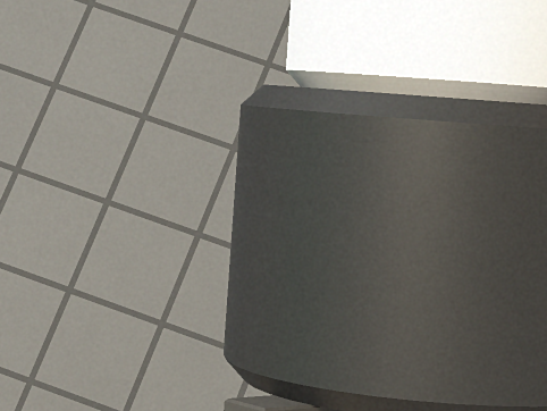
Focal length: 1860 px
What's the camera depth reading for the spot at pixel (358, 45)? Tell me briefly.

The camera is separated from the spot at pixel (358, 45) by 325 mm.

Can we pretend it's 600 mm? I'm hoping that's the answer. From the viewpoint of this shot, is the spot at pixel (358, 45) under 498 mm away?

yes

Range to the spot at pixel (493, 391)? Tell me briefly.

In camera coordinates, the spot at pixel (493, 391) has a depth of 314 mm.

